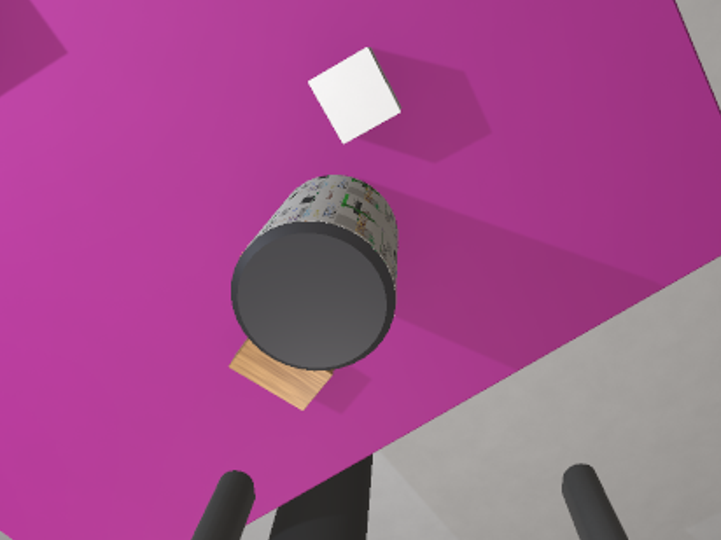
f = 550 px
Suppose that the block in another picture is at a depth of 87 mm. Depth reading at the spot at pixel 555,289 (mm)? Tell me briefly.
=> It's 355 mm away.
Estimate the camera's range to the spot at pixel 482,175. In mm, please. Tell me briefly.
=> Roughly 333 mm from the viewpoint.
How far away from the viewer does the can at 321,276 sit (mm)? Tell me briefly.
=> It's roughly 245 mm from the lens.
